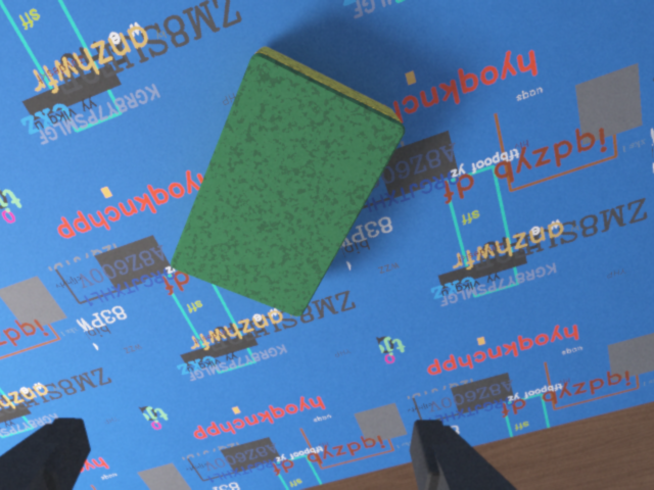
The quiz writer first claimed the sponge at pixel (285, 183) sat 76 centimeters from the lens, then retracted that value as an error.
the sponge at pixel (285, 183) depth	22 centimeters
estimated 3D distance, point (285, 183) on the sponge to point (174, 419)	20 centimeters
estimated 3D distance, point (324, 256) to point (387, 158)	6 centimeters
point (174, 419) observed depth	33 centimeters
